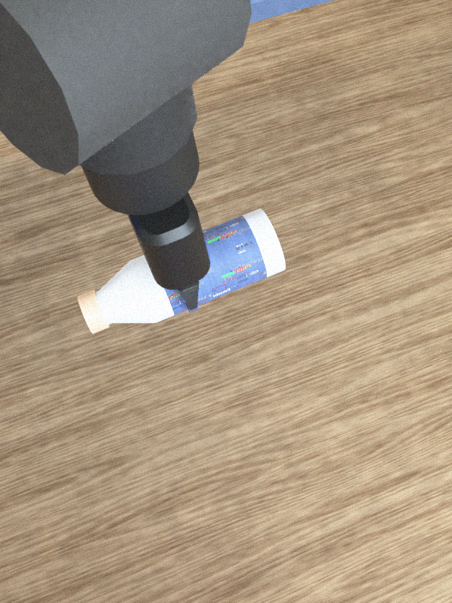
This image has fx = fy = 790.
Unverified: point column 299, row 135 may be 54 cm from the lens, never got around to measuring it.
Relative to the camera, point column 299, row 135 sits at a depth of 180 cm.
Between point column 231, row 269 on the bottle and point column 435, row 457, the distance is 94 cm.
